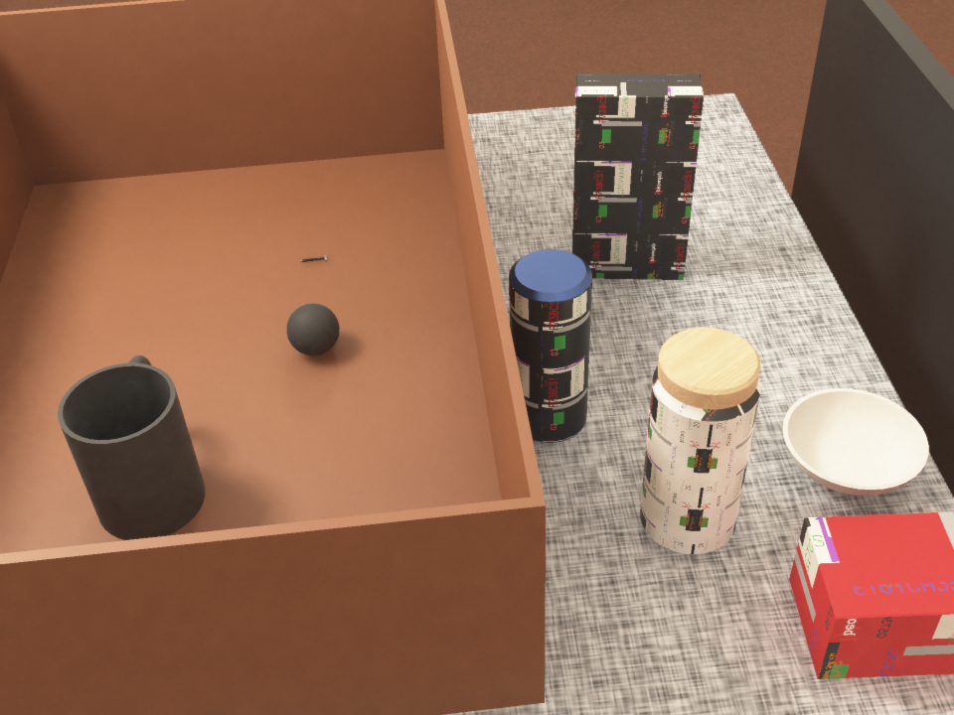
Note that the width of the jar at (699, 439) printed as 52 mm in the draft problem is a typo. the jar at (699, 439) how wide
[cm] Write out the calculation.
Depth ≈ 64.0 cm
Edge pixels: (648, 431), (749, 449)
Size in pixels = √((749 − 648)² + (449 − 431)²) = 103 px
Focal length ≈ 1100 px
Physical size = depth × size in pixels / focal length = 64.0 × 103 / 1100 = 6.0 cm
